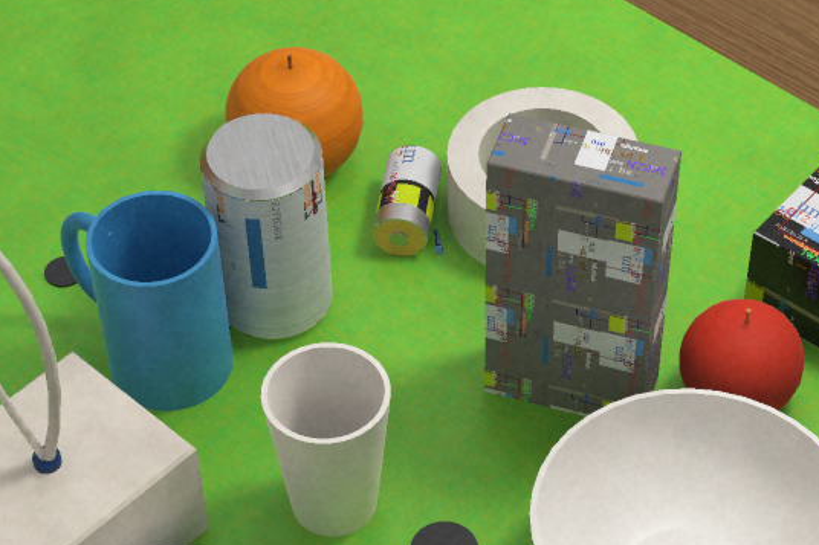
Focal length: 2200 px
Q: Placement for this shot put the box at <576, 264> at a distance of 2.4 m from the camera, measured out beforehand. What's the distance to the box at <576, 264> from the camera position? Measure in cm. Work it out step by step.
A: Depth ≈ 240.0 cm (given)
So the depth is 240.0 cm.
